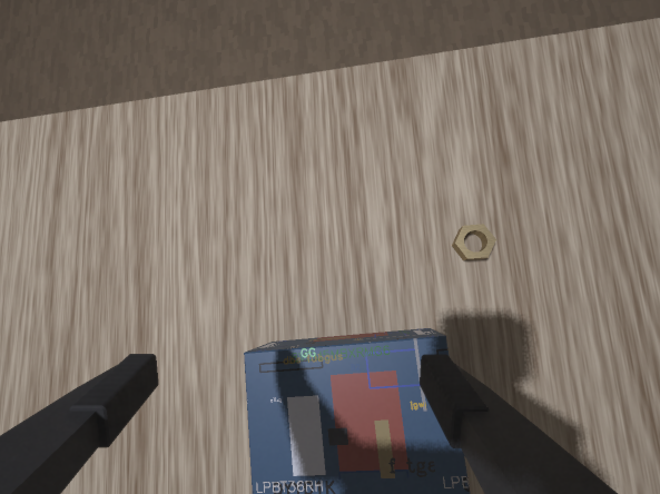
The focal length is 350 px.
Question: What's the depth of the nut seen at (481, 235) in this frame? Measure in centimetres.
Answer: 27.1

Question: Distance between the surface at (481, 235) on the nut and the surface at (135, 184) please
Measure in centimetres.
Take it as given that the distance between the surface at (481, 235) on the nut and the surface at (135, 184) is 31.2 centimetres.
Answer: 31.2

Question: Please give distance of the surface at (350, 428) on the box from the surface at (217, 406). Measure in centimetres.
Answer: 13.2

